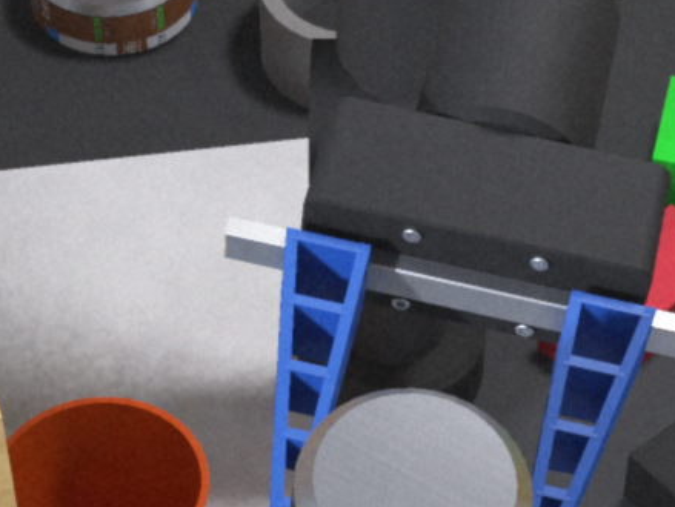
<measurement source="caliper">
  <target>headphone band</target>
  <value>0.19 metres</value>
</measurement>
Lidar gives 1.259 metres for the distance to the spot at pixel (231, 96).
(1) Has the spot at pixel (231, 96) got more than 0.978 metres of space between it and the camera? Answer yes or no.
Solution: yes
